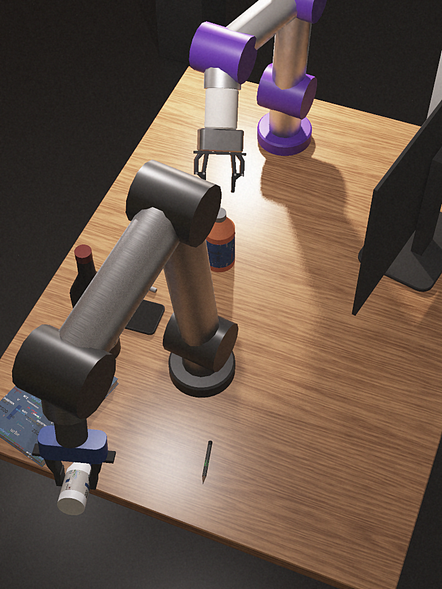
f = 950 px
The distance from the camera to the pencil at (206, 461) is 1.72m.
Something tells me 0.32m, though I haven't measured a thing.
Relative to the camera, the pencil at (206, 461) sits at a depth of 1.72m.
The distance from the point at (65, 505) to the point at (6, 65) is 2.73m.
